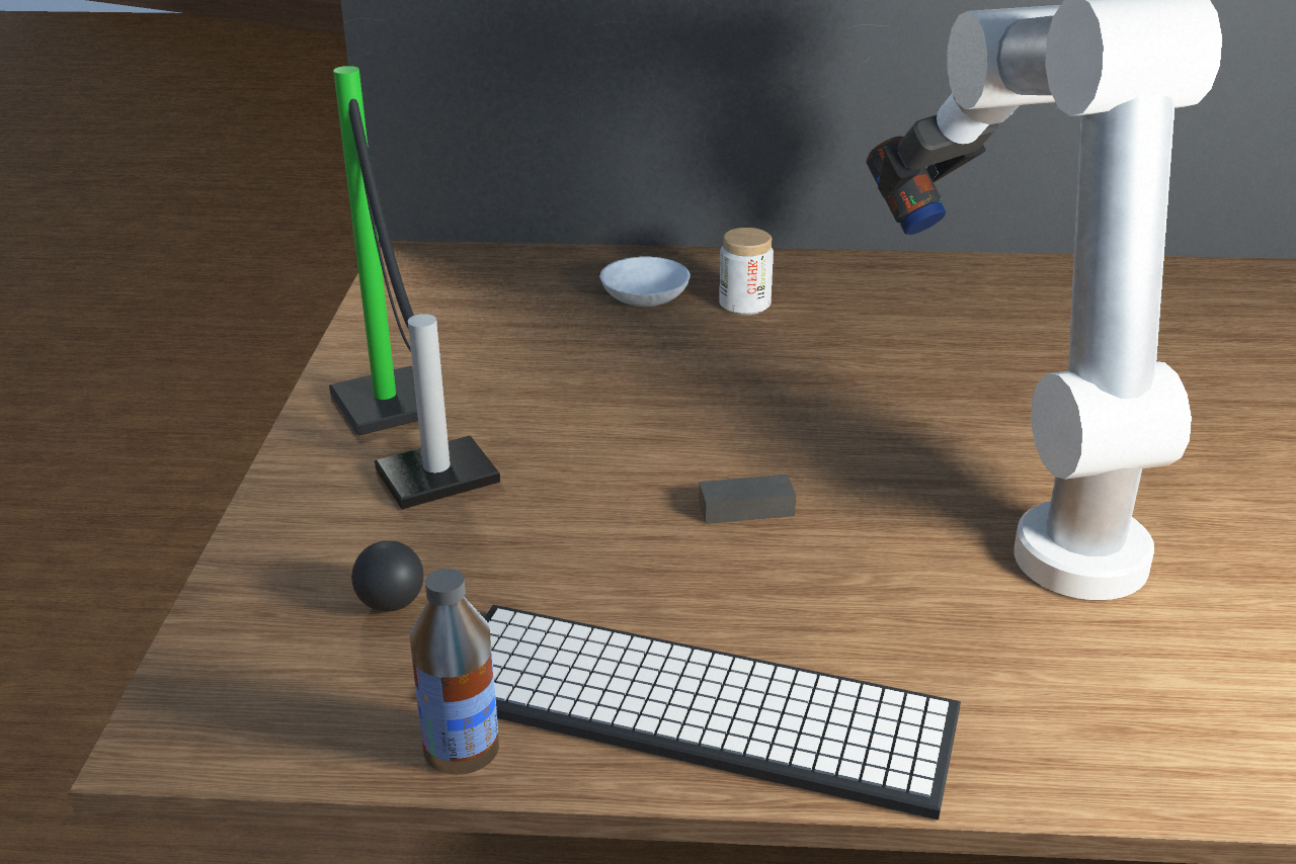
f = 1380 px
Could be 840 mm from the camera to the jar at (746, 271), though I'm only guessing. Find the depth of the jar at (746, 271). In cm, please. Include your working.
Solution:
Physical span ≈ 11.3 cm
Edges: (745, 315), (747, 228)
Apparent span = sqrt((747 - 745)^2 + (315 - 228)^2) = 87 px
Distance = focal length * physical span / apparent span = 1380 * 11.3 / 87 = 179.2 cm
